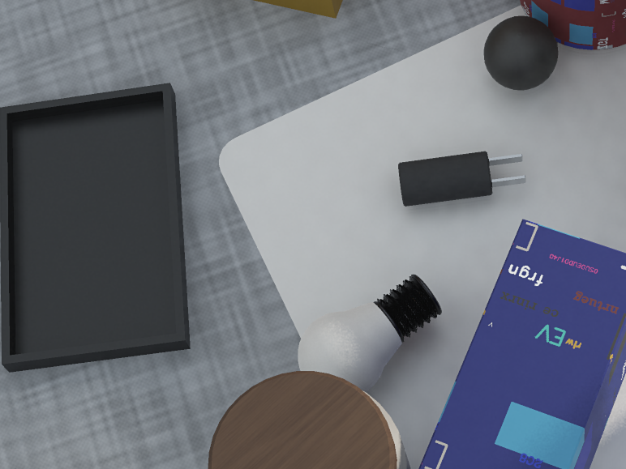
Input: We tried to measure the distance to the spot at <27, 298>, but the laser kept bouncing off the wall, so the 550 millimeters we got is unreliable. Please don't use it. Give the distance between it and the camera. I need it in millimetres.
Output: 887
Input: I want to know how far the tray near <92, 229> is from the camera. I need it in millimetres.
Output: 898
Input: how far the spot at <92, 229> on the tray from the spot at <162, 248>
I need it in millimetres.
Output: 42
